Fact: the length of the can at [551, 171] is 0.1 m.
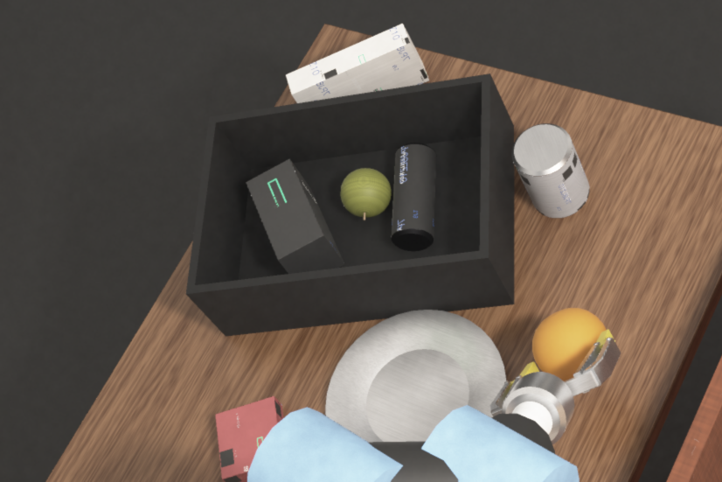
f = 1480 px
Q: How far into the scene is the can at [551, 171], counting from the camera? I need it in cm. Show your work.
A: Real size = 10.0 cm, as given
Endpoints: (532, 126), (568, 215)
Apparent size = √((568 − 532)² + (215 − 126)²) = 96 px
Distance from the camera = focal length × real size / apparent size = 1480 × 10.0 / 96 = 154.2 cm
